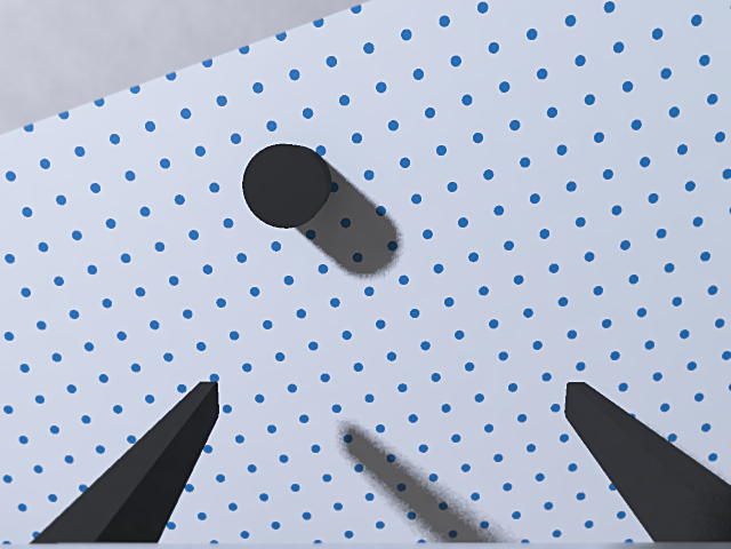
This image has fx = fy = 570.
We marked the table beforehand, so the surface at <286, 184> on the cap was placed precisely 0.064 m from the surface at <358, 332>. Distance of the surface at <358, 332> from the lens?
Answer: 0.204 m
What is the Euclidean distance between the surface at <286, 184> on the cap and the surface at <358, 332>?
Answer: 0.064 m
